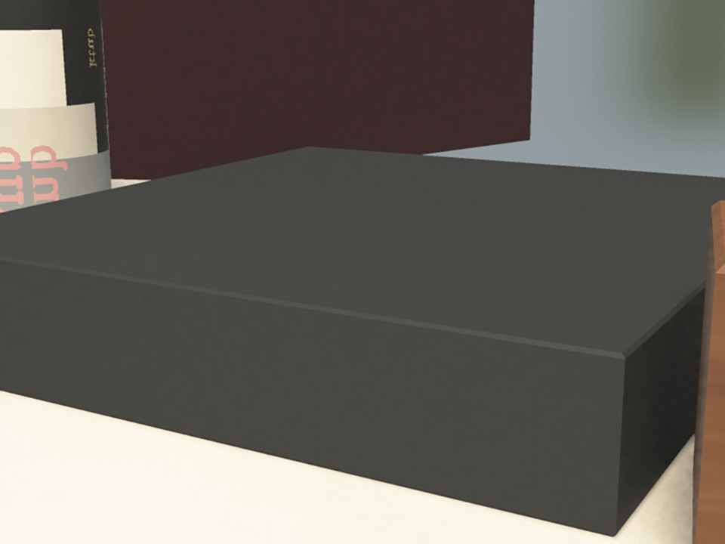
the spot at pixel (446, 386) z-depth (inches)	8.6
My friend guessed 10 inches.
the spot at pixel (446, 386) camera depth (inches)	8.6
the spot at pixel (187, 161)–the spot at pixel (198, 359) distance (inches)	175
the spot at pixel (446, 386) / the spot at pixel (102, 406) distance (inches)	3.7
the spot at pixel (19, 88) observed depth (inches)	16.9
